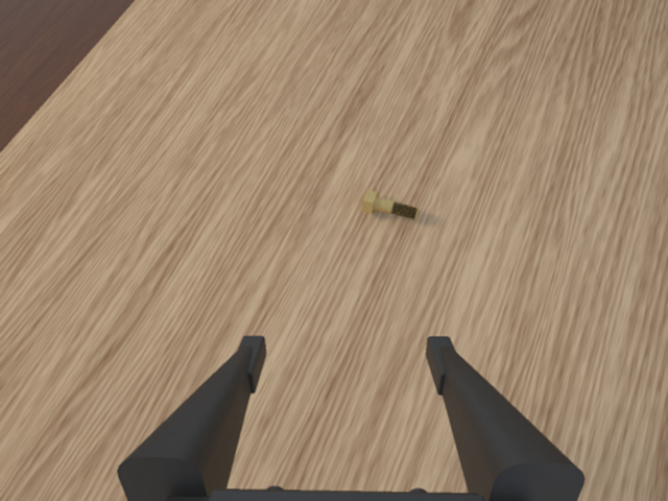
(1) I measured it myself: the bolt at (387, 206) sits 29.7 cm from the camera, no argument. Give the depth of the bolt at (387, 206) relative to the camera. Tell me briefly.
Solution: From what you told me, 29.7 cm.
